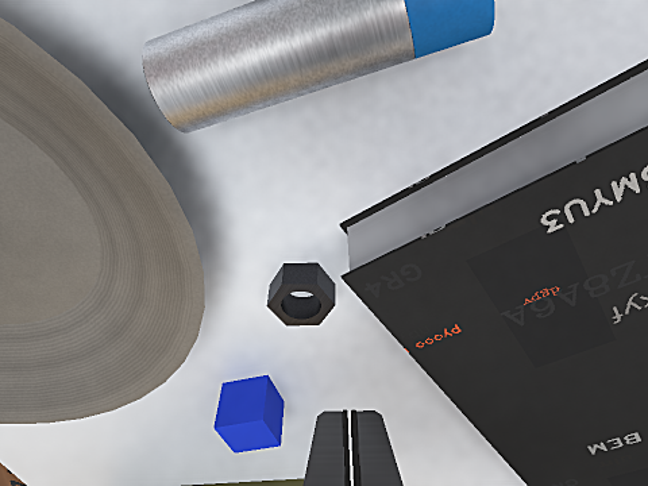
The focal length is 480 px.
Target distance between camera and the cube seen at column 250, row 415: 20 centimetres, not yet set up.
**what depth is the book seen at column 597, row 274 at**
12.6 centimetres

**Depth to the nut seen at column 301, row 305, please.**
16.3 centimetres

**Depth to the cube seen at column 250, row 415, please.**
18.2 centimetres

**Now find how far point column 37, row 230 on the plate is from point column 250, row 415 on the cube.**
9.8 centimetres

